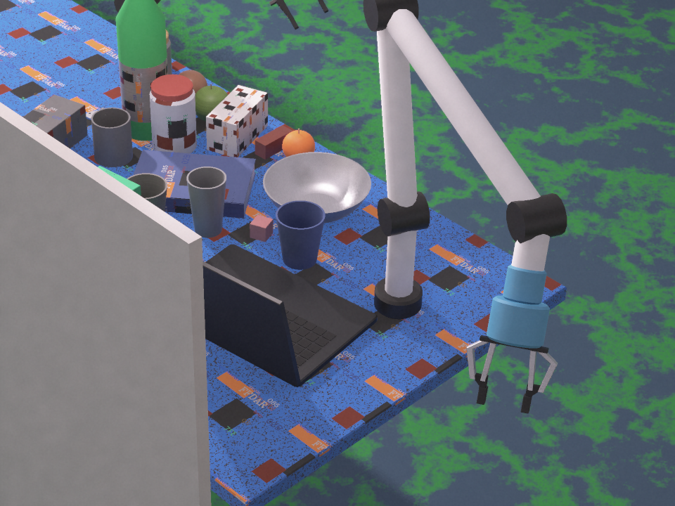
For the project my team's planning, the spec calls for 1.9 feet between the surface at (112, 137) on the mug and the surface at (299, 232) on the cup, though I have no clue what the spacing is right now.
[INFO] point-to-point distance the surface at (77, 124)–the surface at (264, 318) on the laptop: 2.5 feet
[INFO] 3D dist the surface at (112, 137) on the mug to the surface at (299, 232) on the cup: 1.5 feet
